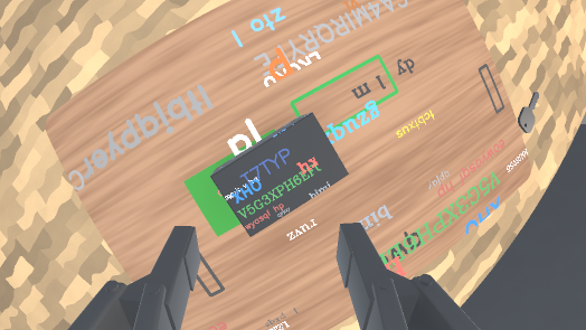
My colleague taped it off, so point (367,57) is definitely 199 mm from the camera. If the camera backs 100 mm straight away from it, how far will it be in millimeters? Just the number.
299

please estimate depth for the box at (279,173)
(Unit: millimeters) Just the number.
155

